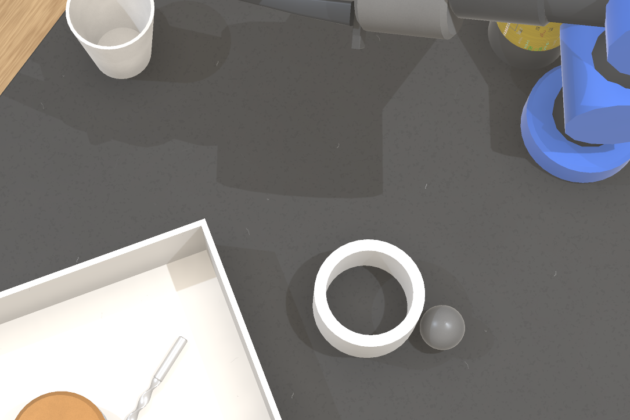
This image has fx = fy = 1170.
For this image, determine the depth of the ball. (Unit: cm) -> 101.3
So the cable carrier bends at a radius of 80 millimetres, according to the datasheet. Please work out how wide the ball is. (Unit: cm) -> 3.9
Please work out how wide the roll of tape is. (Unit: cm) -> 9.5
